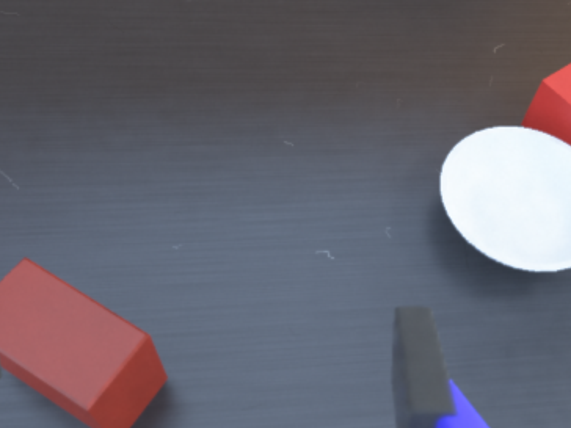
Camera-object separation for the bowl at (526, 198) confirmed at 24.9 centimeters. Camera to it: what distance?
24.9 centimeters

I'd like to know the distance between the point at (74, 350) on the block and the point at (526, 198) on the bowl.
roughly 17.3 centimeters

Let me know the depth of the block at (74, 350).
roughly 17.8 centimeters

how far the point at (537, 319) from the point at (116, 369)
roughly 14.3 centimeters

